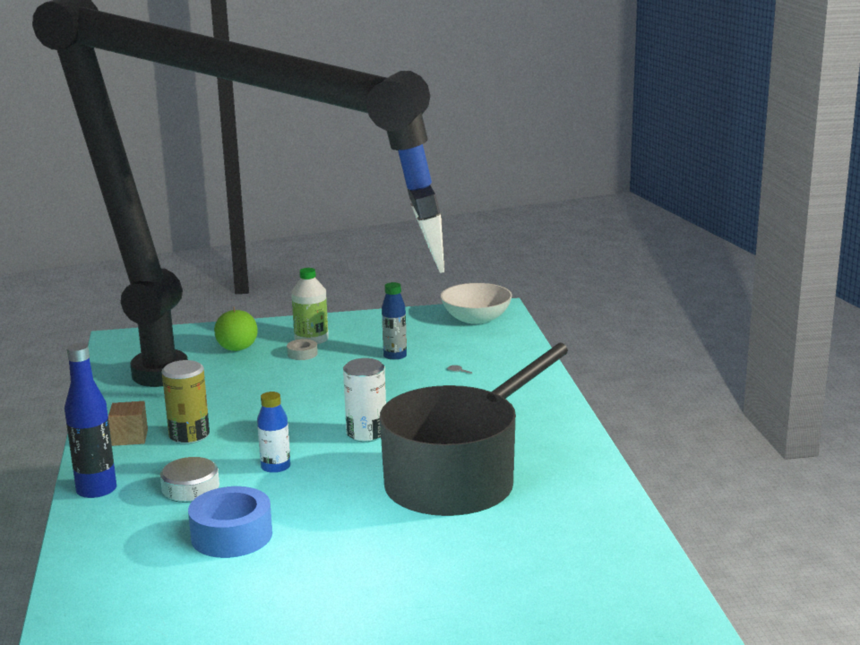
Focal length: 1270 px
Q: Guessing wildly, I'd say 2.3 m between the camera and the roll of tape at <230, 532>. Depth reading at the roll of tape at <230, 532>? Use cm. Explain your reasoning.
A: True size ≈ 10.9 cm
Endpoints: (190, 525), (270, 518)
Size in pixels = sqrt((270 - 190)^2 + (525 - 518)^2) = 80 px
Distance = focal length * true size / size in pixels = 1270 * 10.9 / 80 = 173.0 cm
